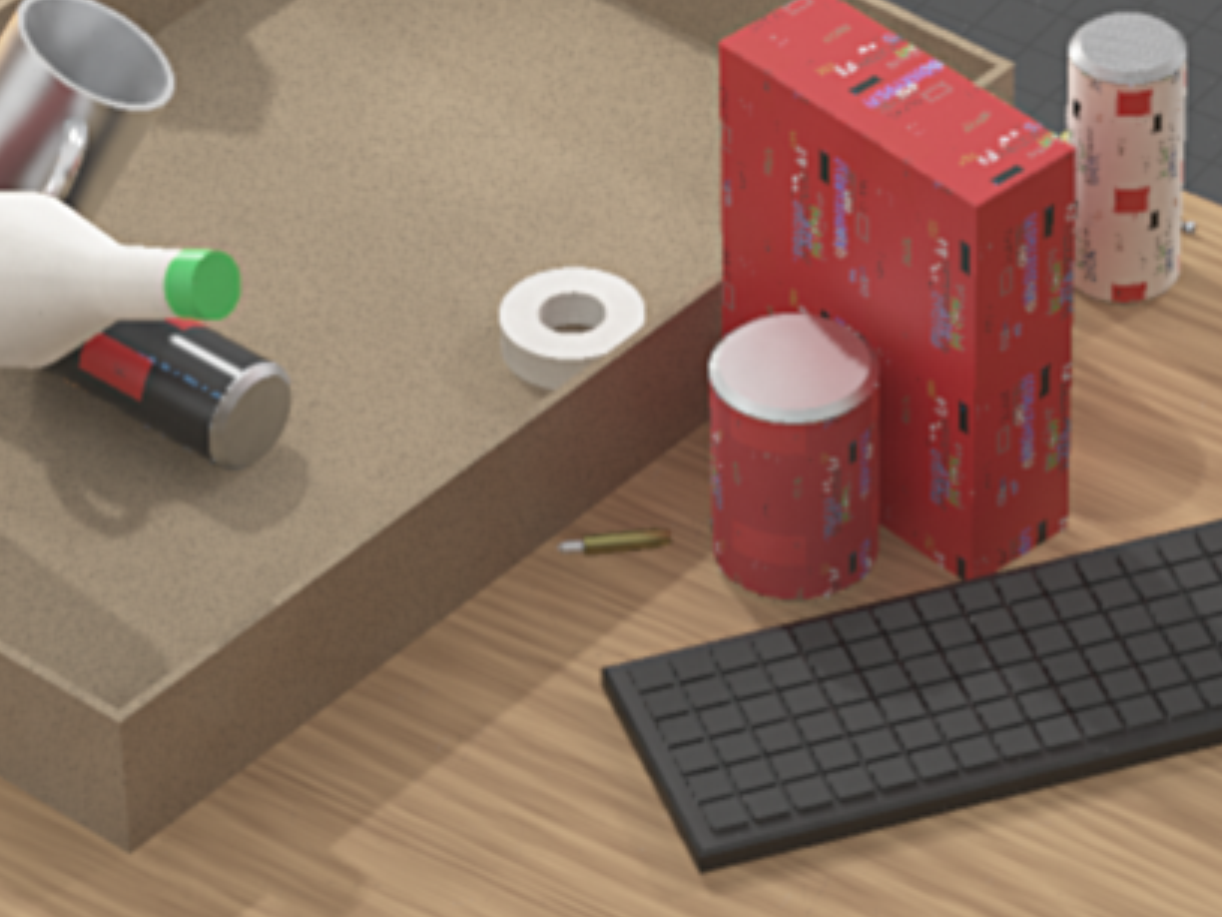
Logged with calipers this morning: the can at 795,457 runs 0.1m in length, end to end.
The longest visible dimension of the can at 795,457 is 0.1m.
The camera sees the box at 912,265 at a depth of 2.69m.
